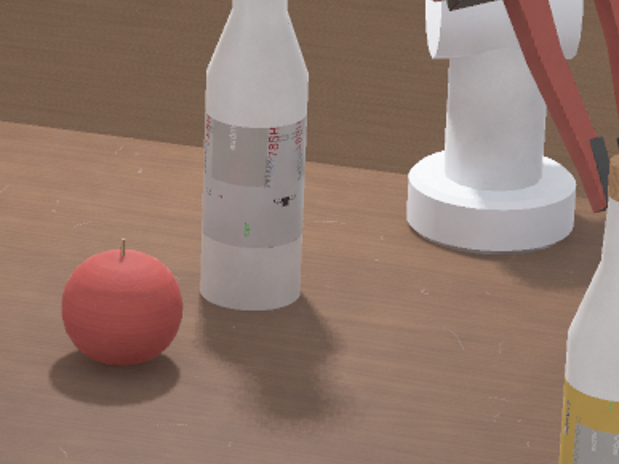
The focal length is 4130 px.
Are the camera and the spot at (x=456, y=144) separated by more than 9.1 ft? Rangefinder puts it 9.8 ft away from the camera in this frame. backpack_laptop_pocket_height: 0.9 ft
Yep.
